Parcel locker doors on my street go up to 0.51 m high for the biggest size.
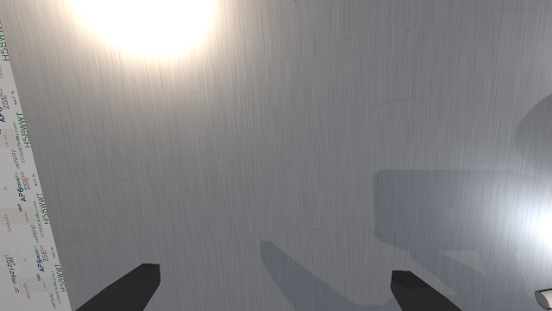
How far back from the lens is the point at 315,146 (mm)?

That's 158 mm.

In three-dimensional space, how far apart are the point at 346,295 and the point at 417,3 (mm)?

Roughly 164 mm in a straight line.

